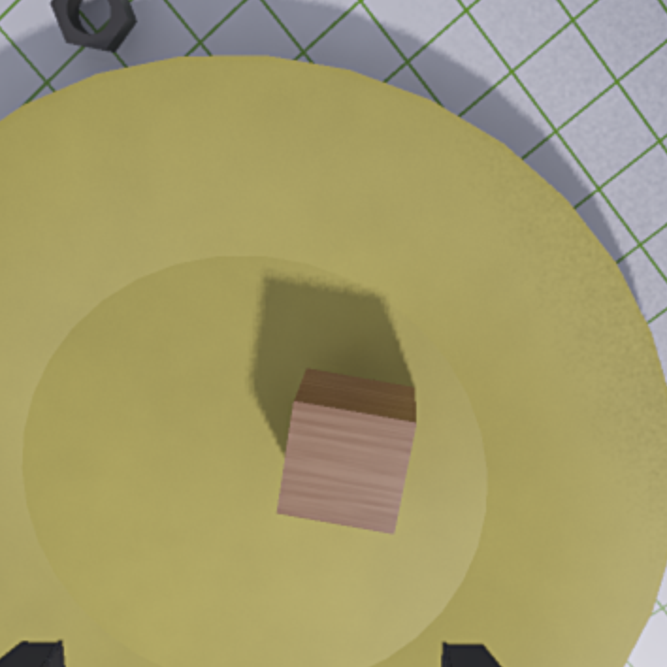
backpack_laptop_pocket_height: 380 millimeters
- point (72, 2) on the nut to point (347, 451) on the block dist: 148 millimeters.
